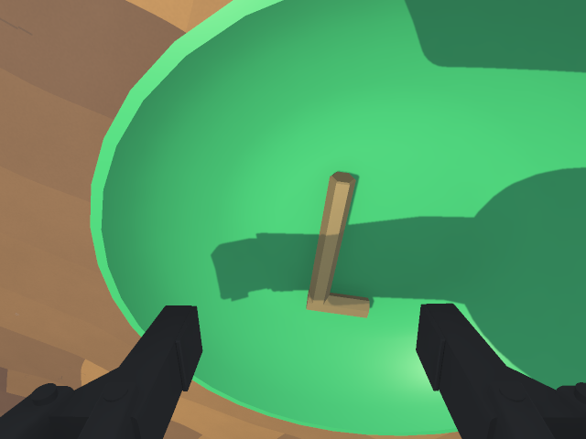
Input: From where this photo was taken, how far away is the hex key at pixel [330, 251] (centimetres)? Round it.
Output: 13cm
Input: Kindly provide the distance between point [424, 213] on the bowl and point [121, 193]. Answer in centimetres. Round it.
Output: 9cm
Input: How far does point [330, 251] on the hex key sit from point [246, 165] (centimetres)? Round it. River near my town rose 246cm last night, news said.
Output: 4cm
